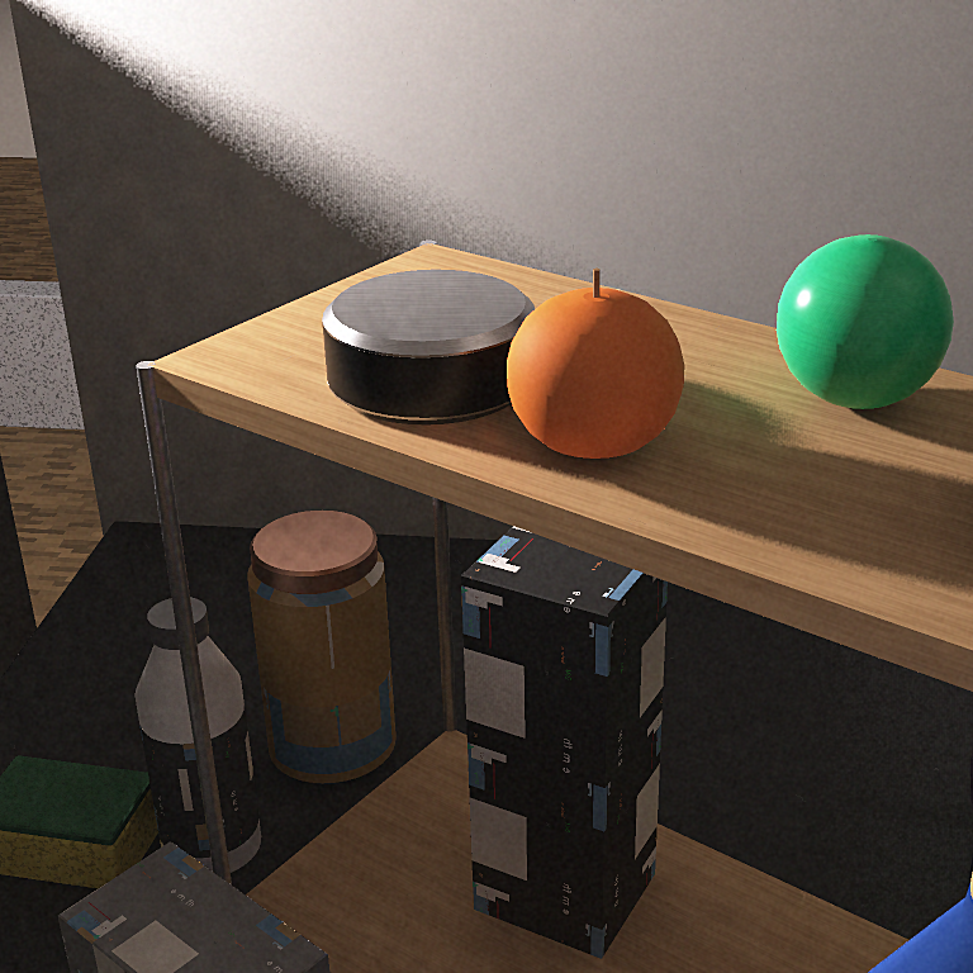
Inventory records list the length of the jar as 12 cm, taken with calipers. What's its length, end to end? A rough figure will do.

12 cm

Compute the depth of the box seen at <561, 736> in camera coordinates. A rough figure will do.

~50 cm

